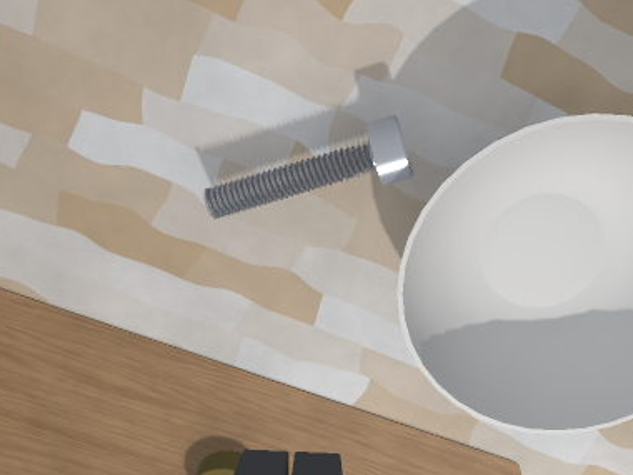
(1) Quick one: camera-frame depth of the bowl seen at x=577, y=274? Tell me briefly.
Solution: Roughly 0.375 meters.
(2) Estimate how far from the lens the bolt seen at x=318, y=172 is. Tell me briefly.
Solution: Approximately 0.34 meters.
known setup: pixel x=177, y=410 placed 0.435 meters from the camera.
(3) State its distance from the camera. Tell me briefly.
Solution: Depth: 0.435 meters.
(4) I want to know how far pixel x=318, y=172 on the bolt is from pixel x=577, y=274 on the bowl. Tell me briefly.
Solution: 0.182 meters
